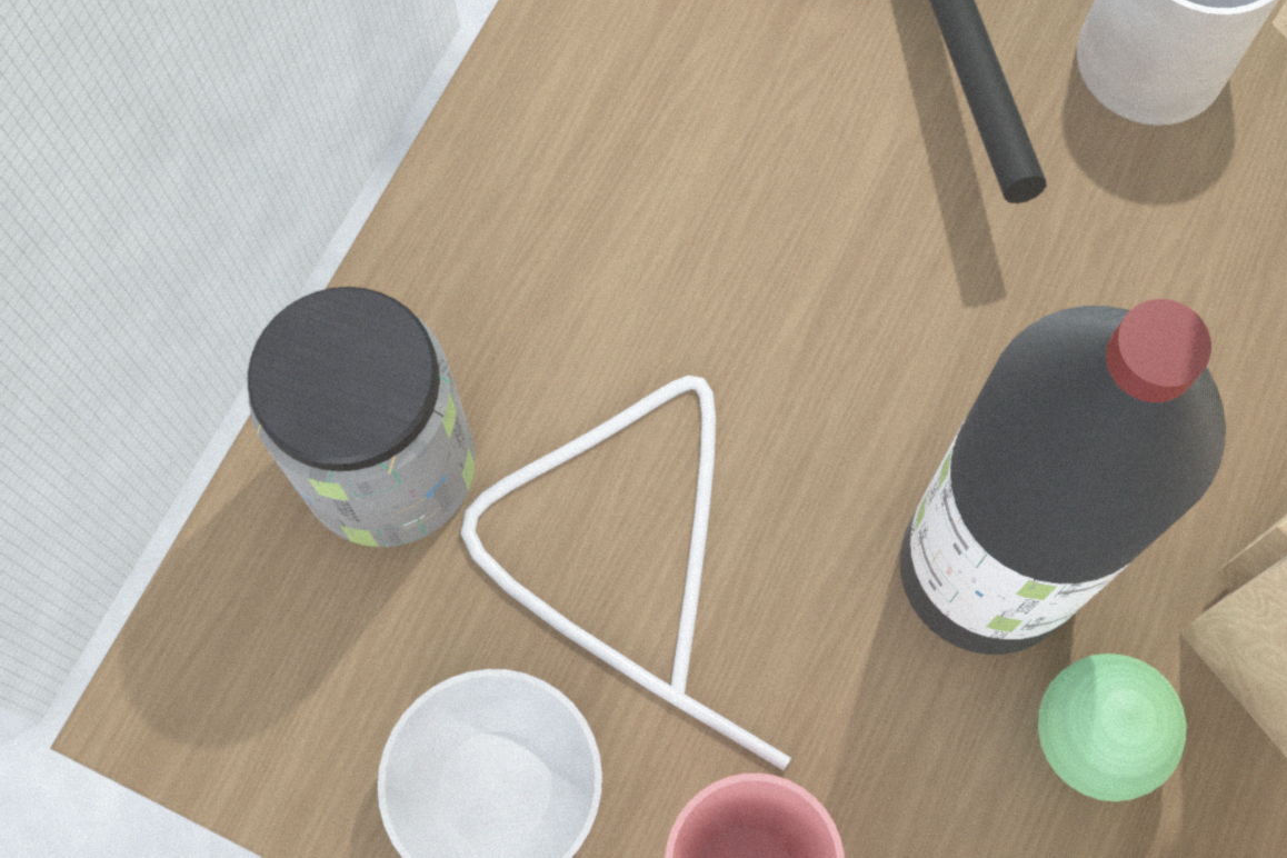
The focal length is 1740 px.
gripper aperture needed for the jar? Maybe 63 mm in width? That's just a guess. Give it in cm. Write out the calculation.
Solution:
Depth: about 74.1 cm
Opposite edges: (282, 470), (446, 361)
Span in pixels = sqrt((446 - 282)^2 + (470 - 361)^2) = 197 px
Physical span = depth * span in pixels / focal length = 74.1 * 197 / 1740 = 8.4 cm
